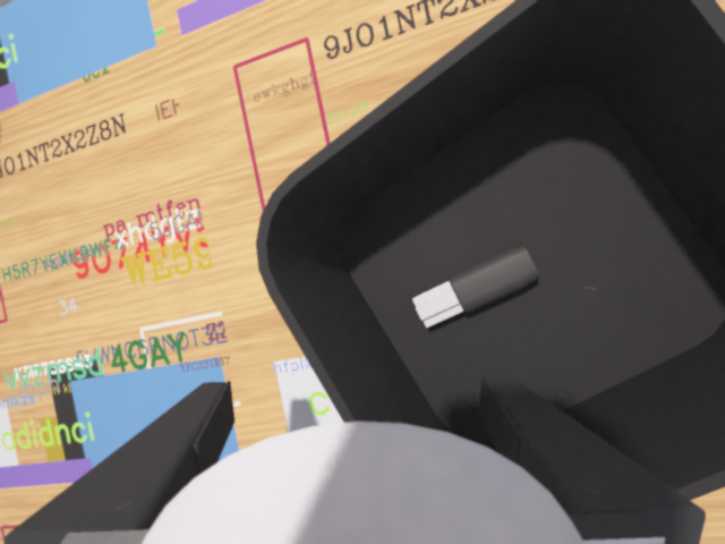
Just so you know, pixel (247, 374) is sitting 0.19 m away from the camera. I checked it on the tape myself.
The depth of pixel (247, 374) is 0.19 m.
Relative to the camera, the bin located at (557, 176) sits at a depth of 0.15 m.
